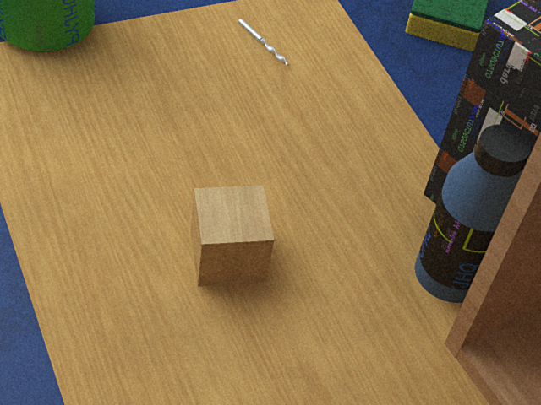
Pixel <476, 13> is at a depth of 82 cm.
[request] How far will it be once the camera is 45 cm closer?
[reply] 37 cm
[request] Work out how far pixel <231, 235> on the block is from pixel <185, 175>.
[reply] 10.3 cm
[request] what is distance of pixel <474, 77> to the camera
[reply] 62.6 cm
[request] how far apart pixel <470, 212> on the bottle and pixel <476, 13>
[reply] 28.1 cm
